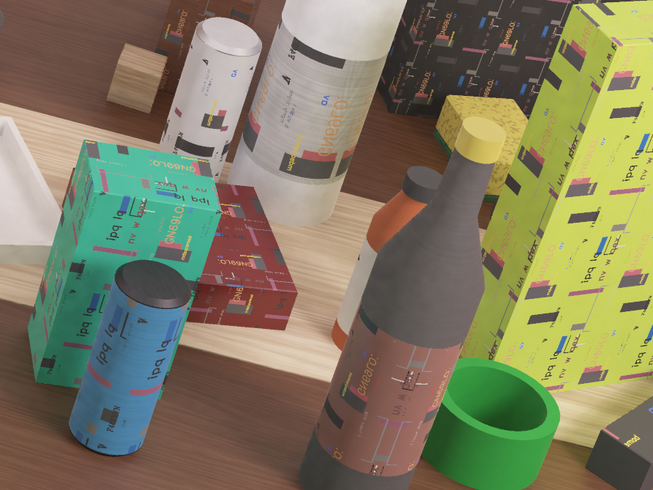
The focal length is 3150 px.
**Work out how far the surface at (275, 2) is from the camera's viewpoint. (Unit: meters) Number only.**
2.78

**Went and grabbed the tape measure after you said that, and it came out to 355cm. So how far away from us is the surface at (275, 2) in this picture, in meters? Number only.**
3.55

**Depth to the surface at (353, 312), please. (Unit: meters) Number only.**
2.97

